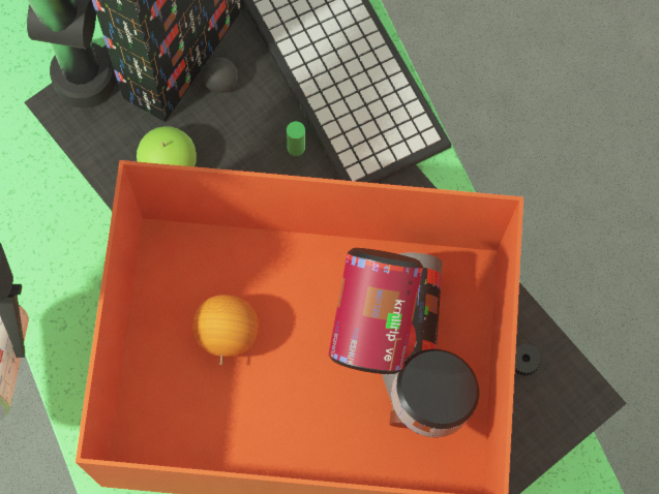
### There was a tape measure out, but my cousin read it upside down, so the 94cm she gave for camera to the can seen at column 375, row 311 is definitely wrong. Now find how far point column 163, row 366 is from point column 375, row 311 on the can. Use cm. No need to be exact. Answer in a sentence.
That's roughly 29cm.

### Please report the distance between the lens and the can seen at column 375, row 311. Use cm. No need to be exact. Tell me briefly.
Approximately 129cm.

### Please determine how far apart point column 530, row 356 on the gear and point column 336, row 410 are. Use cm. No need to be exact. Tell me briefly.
Somewhere around 21cm.

